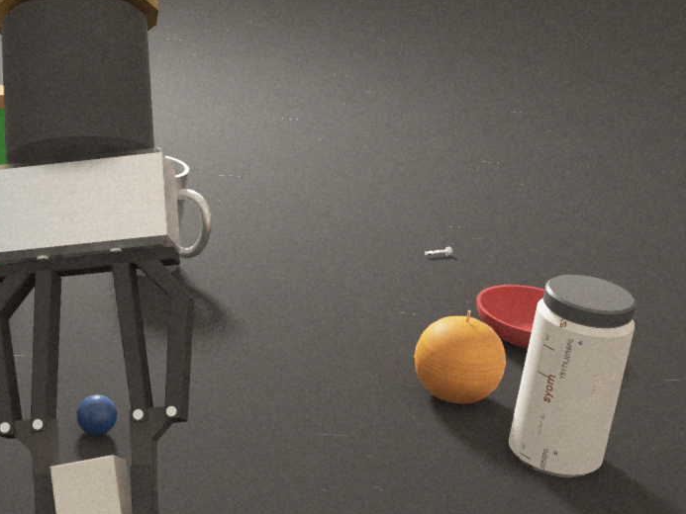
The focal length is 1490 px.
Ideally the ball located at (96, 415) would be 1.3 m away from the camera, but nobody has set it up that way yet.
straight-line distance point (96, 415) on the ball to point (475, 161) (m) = 0.899
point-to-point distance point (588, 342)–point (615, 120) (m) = 1.116
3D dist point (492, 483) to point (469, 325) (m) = 0.152
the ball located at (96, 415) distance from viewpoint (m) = 1.119
